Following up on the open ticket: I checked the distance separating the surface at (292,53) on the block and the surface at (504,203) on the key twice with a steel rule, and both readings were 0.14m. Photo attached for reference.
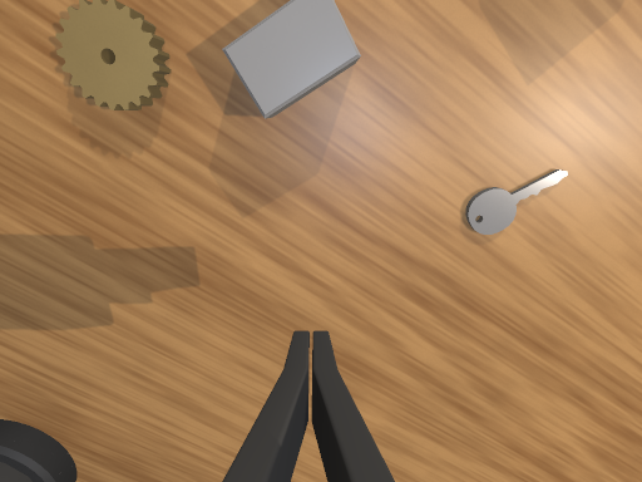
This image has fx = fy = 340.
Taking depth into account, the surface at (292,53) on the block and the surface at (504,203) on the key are 0.14m apart.
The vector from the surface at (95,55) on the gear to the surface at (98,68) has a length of 0.005m.
